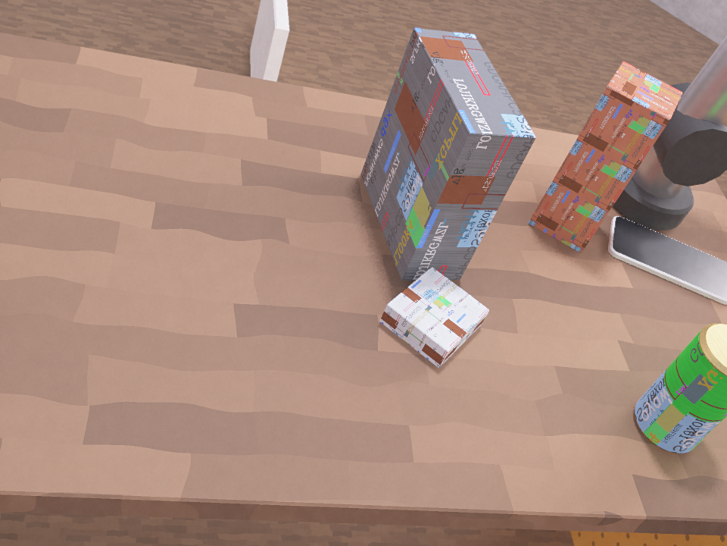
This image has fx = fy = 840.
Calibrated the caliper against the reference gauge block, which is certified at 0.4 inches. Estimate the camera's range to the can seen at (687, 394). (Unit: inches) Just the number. 29.3
